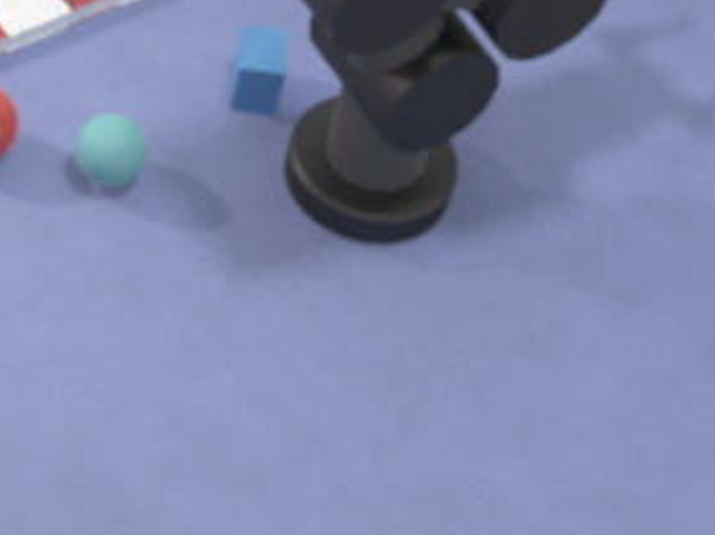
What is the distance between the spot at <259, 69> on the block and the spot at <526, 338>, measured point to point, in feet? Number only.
1
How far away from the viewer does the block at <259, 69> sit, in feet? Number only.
7.4
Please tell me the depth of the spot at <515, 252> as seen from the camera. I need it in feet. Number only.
7.4
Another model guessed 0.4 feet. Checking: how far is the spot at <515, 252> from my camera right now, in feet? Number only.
7.4
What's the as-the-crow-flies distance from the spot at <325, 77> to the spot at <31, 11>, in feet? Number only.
0.8
